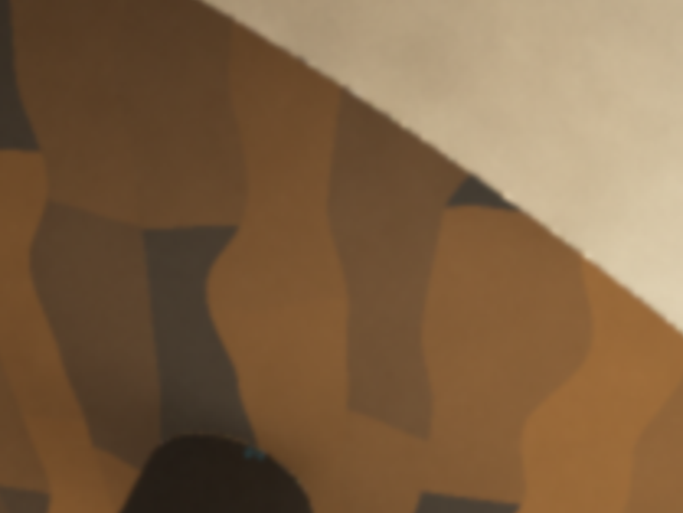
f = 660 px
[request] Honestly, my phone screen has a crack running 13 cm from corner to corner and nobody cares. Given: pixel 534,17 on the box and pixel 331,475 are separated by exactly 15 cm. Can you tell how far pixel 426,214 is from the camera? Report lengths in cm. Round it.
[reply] 16 cm
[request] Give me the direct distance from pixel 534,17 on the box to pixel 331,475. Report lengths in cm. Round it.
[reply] 15 cm
